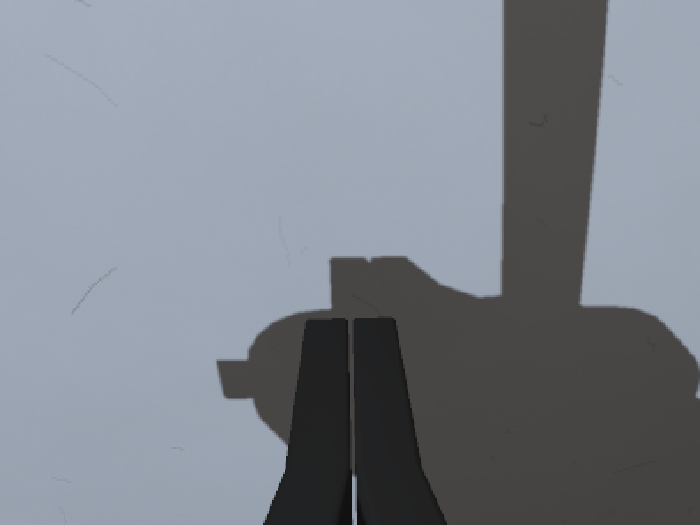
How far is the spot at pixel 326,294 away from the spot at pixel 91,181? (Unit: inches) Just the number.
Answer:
2.1
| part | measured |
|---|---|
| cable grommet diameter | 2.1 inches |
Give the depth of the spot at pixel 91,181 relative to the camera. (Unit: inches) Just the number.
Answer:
5.3
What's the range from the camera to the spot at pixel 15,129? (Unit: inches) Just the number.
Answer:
5
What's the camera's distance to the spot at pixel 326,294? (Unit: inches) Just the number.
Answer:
6.1
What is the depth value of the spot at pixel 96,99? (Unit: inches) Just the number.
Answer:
4.9
